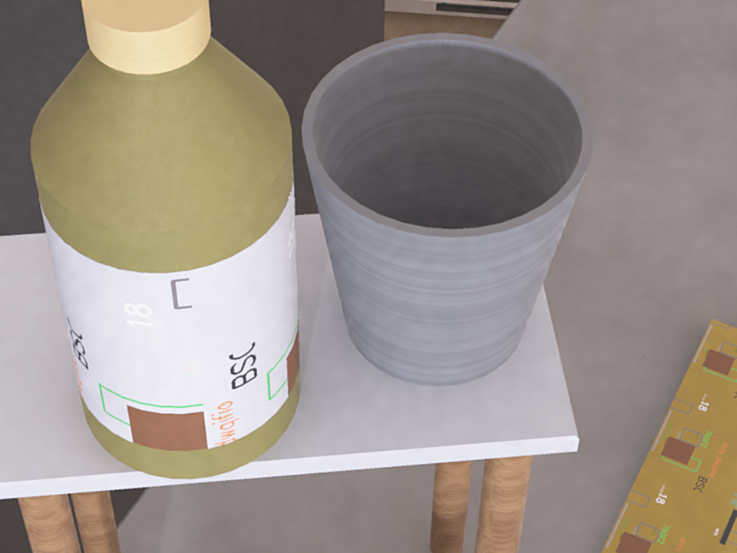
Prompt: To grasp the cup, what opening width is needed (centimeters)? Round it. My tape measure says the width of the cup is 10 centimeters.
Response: 10 centimeters

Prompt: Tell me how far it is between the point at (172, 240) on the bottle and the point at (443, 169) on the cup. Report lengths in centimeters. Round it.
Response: 18 centimeters

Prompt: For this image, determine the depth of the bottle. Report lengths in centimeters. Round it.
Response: 52 centimeters

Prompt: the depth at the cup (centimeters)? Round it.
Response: 67 centimeters

